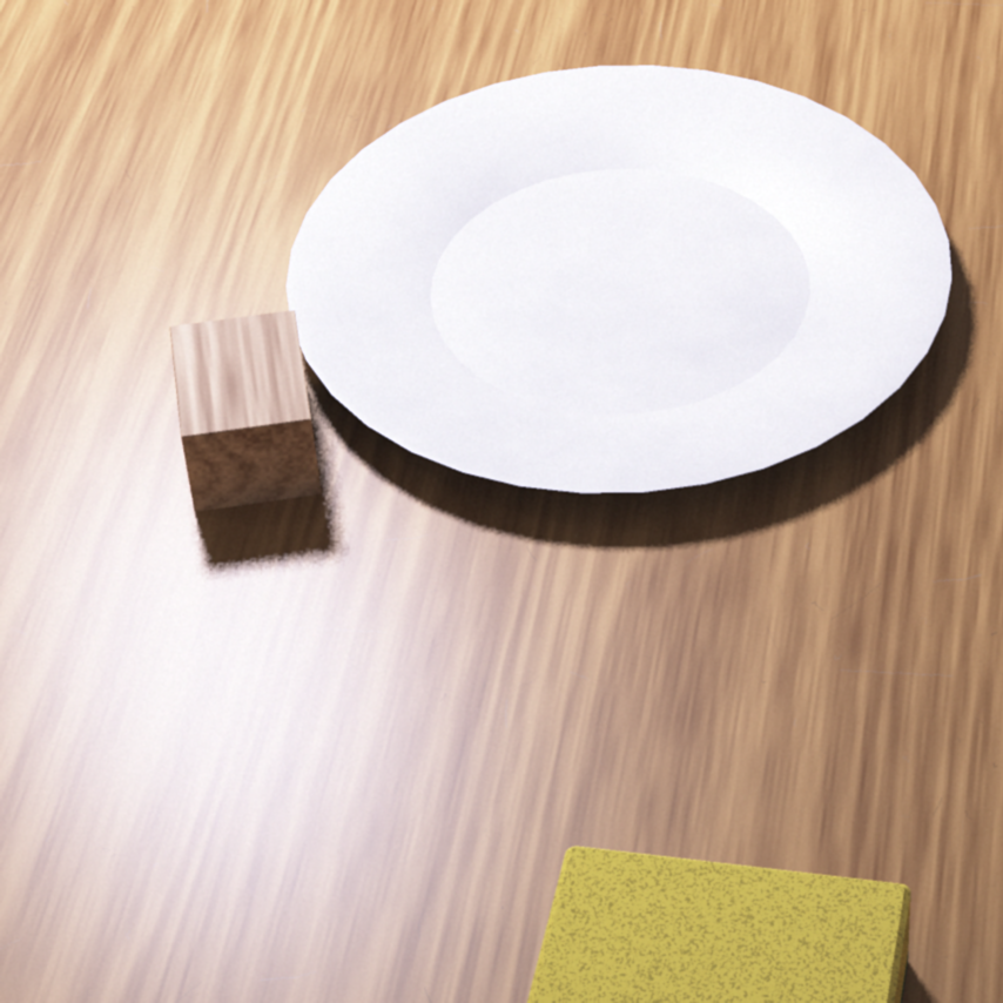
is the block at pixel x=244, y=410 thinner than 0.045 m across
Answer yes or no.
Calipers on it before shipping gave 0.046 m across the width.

no

